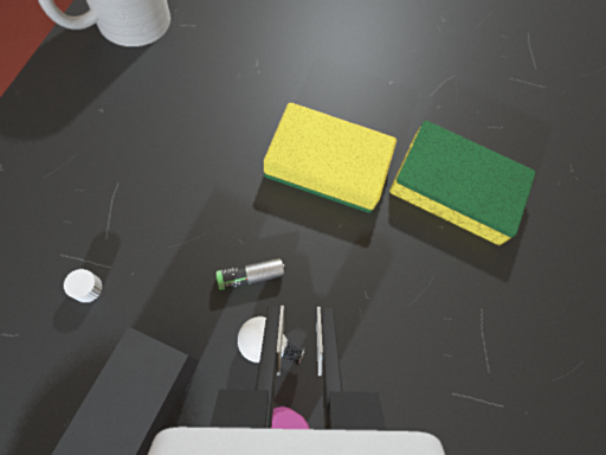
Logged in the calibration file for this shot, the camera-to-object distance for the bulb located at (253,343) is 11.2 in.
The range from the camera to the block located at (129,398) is 9.7 in.
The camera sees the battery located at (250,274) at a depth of 12.5 in.
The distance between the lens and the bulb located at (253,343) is 11.2 in.
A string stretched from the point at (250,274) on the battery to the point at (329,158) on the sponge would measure 4.4 in.
